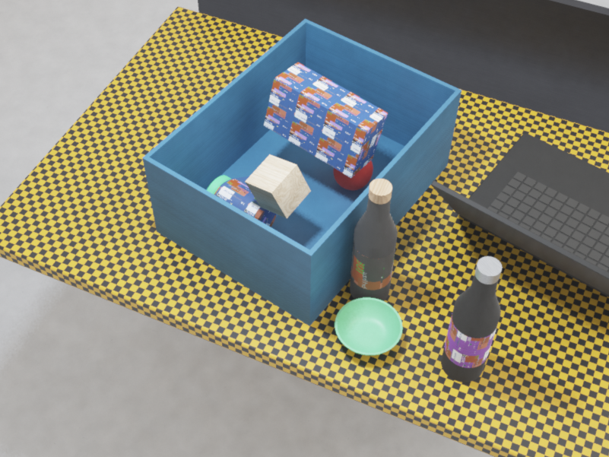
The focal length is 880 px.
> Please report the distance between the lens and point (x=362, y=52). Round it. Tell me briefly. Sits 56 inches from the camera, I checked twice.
Seen from the camera, point (x=362, y=52) lies at a depth of 56 inches.
